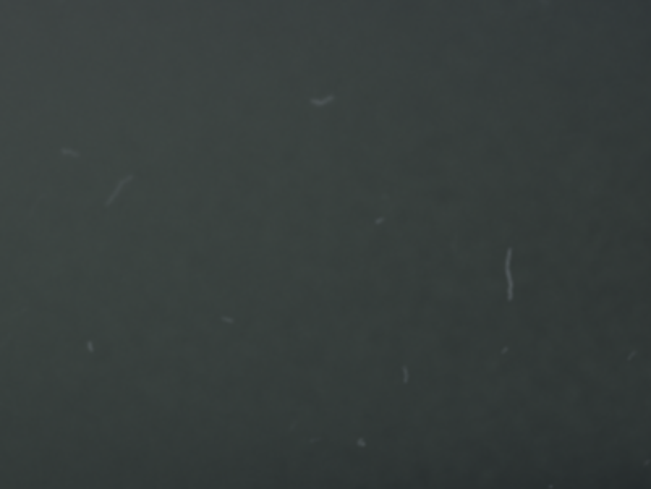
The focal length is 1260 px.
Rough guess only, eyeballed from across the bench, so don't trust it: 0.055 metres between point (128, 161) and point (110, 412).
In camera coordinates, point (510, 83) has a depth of 0.123 metres.
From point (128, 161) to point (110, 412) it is 0.032 metres.
